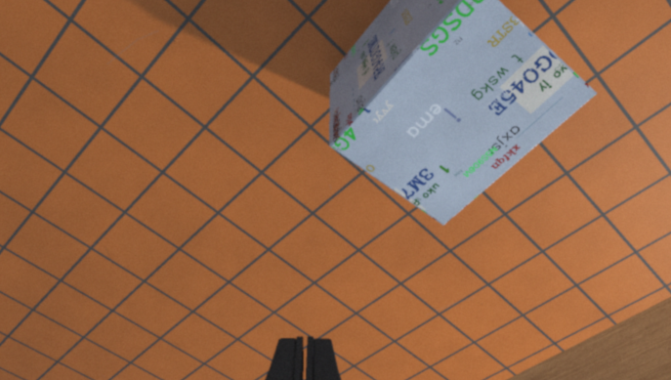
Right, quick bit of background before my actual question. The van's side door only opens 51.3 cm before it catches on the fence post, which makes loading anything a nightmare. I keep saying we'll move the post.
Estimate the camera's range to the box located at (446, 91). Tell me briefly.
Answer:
About 18.9 cm from the camera.
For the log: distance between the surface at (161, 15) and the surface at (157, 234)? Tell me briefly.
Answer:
15.2 cm
